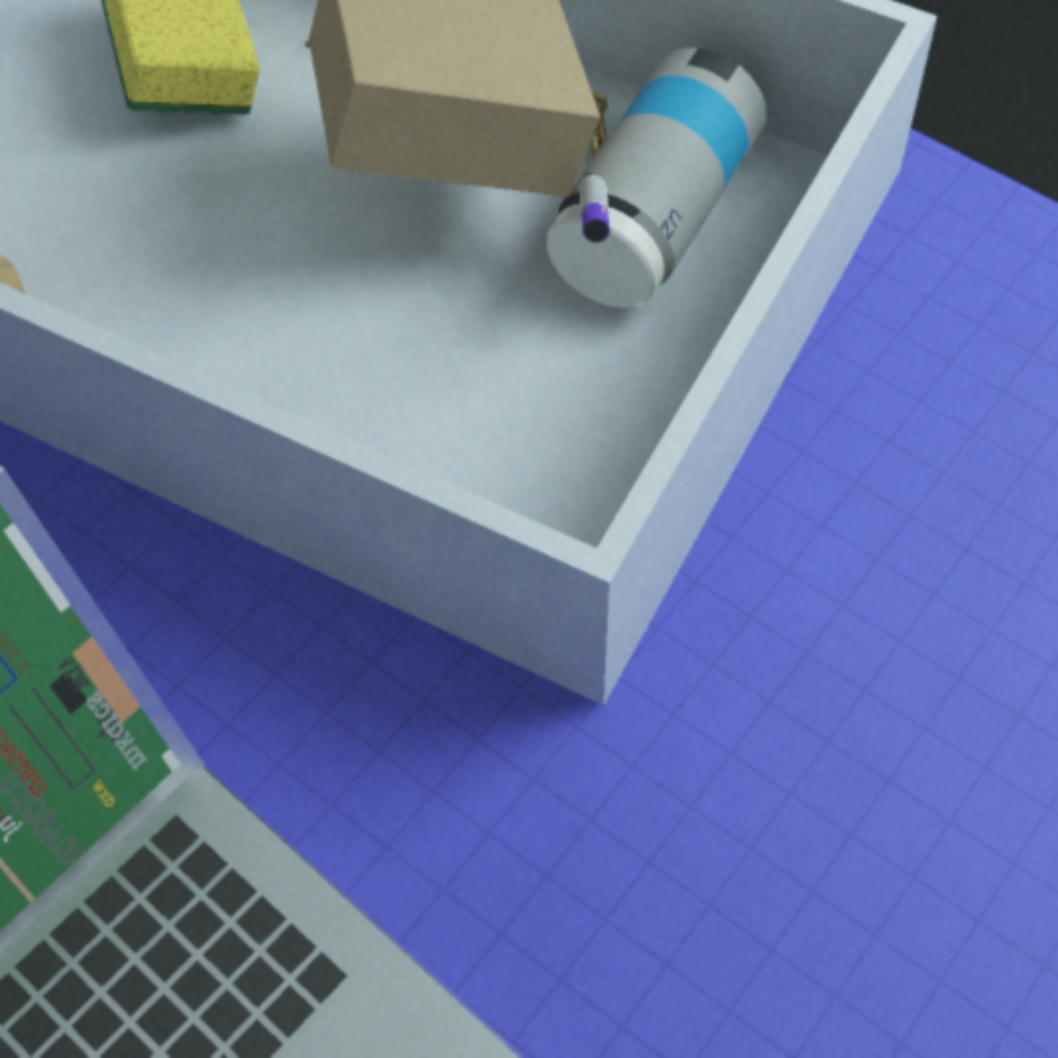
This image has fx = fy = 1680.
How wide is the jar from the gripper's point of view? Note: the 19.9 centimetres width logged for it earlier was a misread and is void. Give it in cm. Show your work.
Depth ≈ 93.0 cm
Opposite edges: (604, 142), (709, 212)
Size in pixels = sqrt((709 - 604)^2 + (212 - 142)^2) = 126 px
Real size = depth * size in pixels / focal length = 93.0 * 126 / 1680 = 7.0 cm
